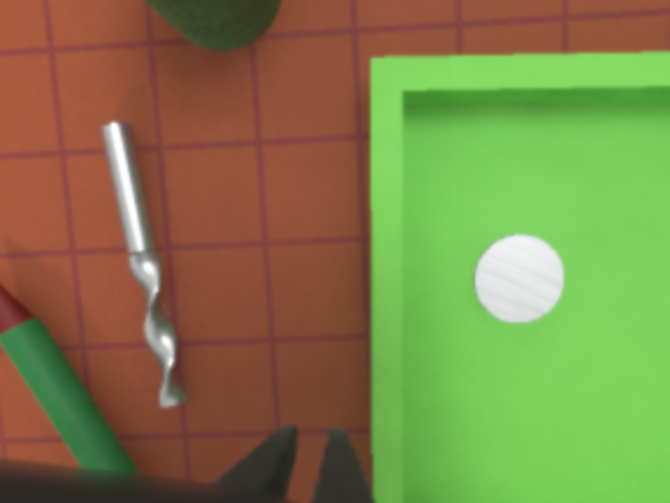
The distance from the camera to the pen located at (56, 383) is 13.5 centimetres.
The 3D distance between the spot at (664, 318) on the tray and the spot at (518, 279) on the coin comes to 3.6 centimetres.
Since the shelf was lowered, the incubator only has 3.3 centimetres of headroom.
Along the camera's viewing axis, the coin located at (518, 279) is 12.7 centimetres out.
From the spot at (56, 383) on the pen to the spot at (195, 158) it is 6.2 centimetres.
